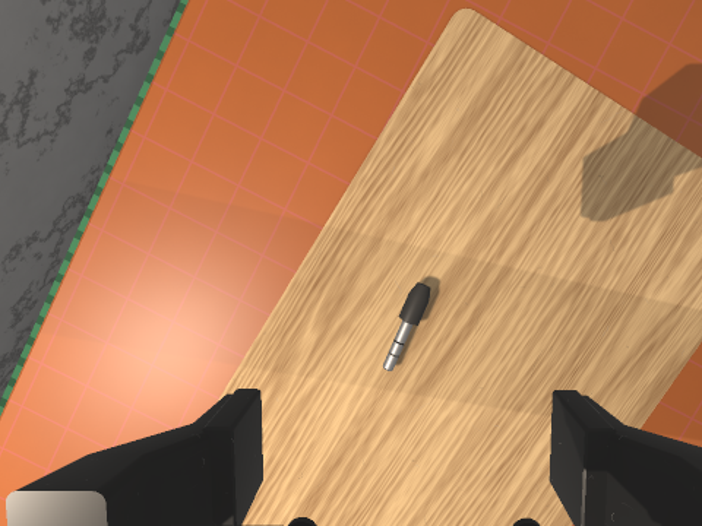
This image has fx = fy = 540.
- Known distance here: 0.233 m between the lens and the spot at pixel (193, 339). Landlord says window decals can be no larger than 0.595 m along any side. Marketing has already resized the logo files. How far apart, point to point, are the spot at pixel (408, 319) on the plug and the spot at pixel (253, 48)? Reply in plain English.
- I get 0.125 m.
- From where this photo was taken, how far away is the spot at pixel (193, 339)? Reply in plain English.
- It's 0.233 m away.
